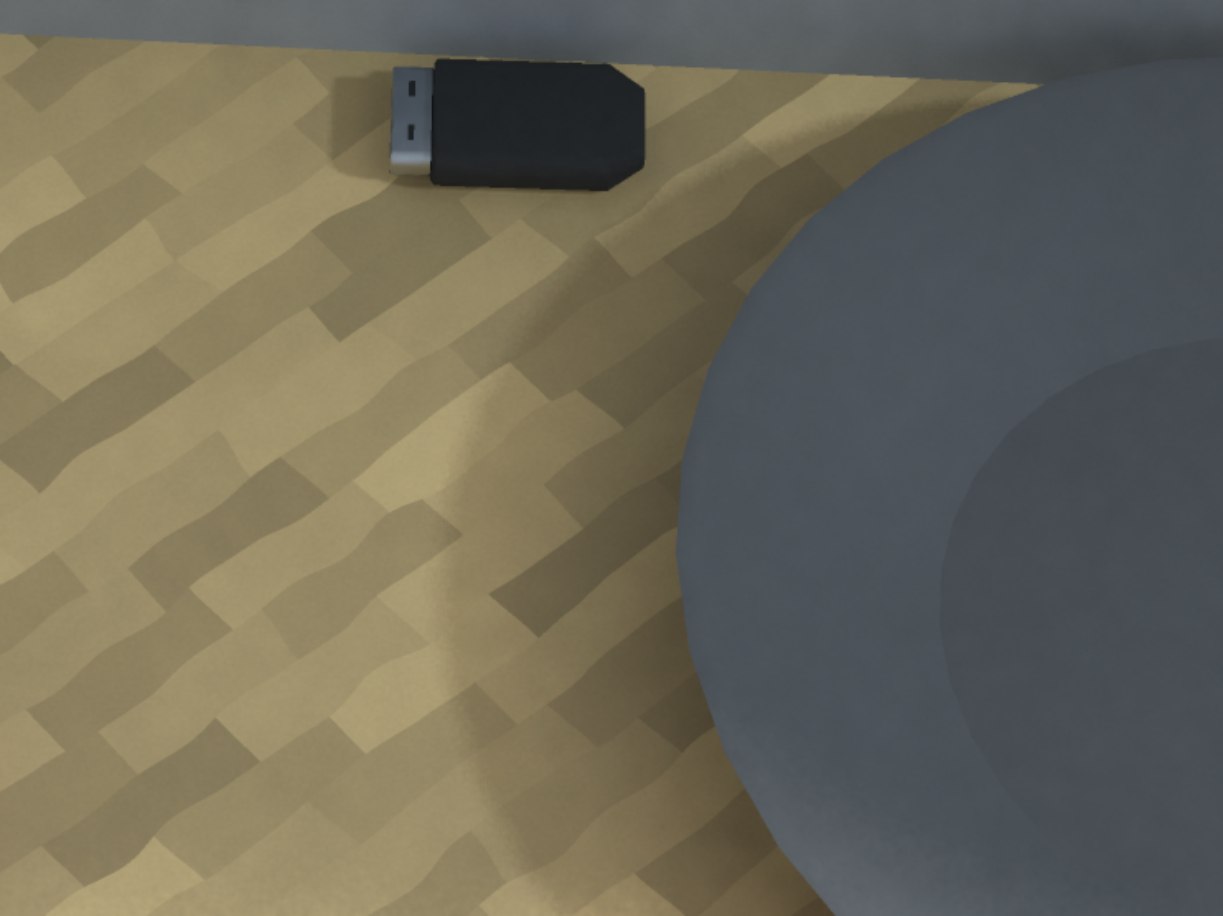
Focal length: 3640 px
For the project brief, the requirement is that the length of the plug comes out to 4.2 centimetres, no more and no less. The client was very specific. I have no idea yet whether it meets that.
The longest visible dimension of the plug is 4.3 centimetres.
